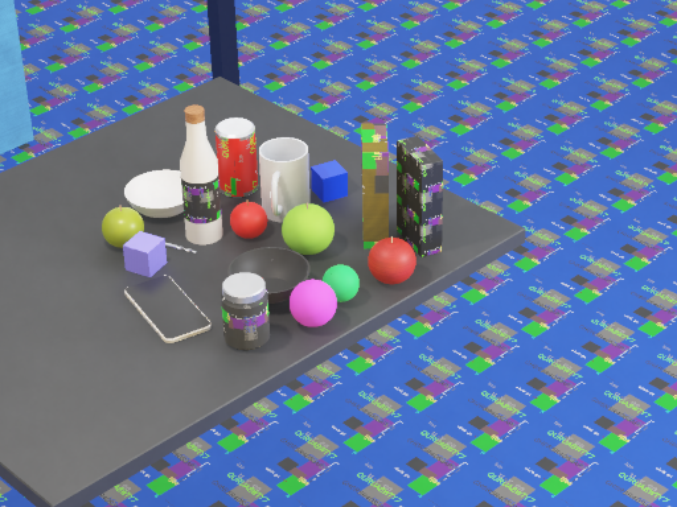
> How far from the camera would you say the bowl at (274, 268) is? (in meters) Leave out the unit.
2.54
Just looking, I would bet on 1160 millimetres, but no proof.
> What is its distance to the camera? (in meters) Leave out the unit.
2.54
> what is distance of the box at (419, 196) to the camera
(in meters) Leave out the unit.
2.53
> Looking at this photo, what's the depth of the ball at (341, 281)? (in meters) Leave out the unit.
2.45
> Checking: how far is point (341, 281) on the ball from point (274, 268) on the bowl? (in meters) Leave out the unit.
0.14
